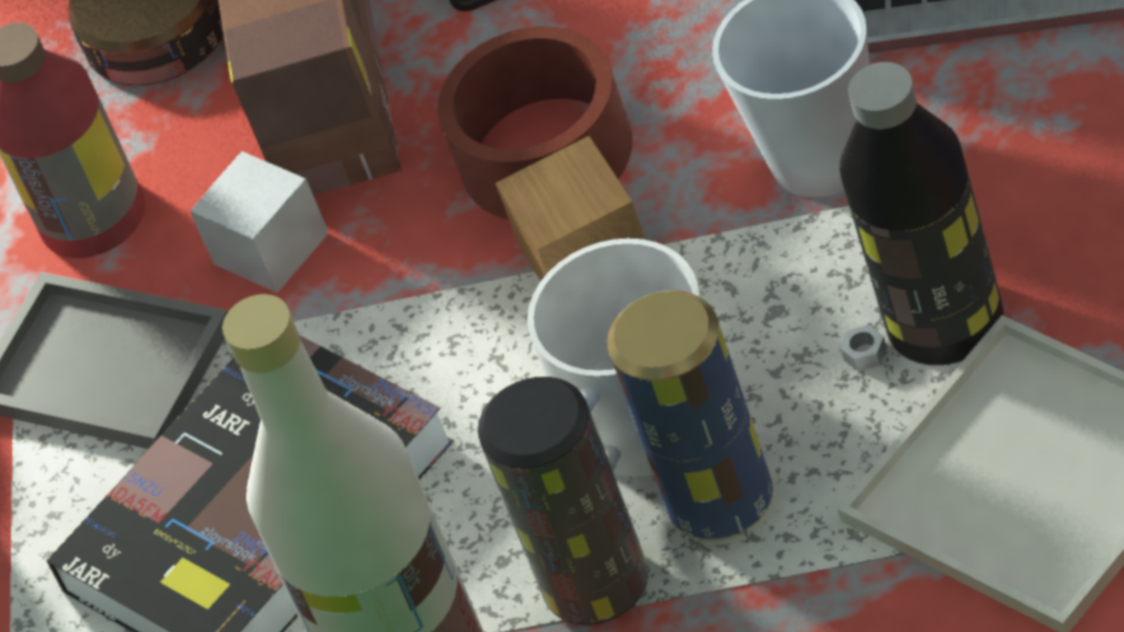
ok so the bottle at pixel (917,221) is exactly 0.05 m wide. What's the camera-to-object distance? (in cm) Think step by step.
True size: about 5.0 cm (your figure)
Opposite edges: (855, 230), (974, 196)
Size in the image = sqrt((974 - 855)^2 + (230 - 196)^2) = 124 px
Focal length: about 4740 px
Distance from the camera = focal length * true size / size in the image = 4740 * 5.0 / 124 = 191.1 cm
